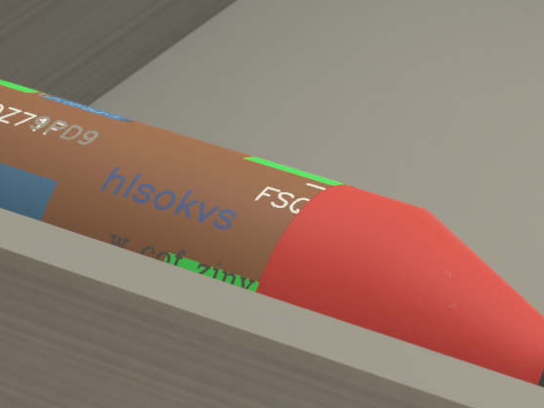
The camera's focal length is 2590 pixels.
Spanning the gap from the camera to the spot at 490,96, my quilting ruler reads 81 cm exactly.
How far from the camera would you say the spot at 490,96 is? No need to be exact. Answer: That's given as 81 cm.
